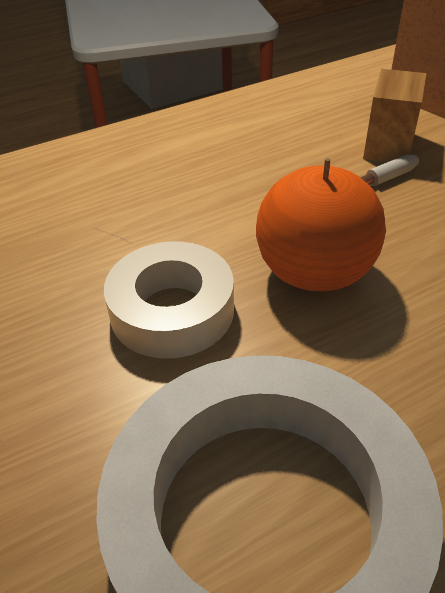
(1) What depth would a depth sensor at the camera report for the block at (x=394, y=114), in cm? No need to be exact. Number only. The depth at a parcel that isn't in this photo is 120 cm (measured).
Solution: 35
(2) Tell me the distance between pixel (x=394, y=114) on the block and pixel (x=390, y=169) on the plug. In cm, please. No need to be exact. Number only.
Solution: 3
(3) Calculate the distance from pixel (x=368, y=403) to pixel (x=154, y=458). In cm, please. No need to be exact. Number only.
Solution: 8
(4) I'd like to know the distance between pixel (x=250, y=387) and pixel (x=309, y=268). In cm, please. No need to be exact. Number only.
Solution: 7
